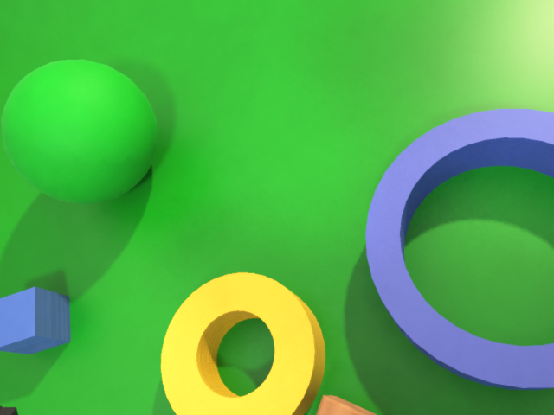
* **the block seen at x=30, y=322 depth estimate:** 21.4 cm
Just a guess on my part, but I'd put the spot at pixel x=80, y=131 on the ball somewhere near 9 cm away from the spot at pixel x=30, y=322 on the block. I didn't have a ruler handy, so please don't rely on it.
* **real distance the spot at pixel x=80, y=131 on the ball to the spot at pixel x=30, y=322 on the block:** 8.6 cm
